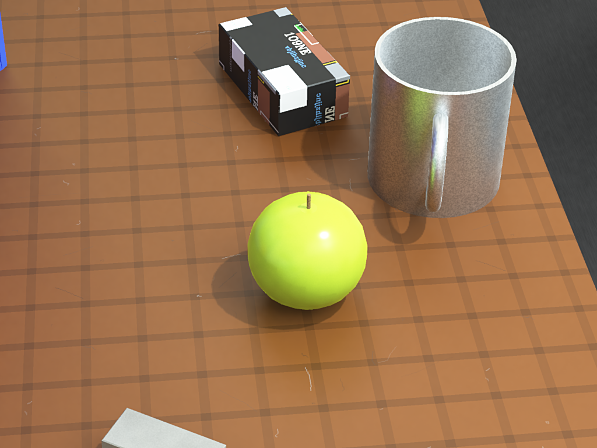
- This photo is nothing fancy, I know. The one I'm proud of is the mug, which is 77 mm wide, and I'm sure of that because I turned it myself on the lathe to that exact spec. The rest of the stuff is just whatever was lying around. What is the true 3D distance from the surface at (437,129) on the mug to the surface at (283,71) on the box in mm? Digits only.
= 149
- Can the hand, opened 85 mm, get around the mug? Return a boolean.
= True
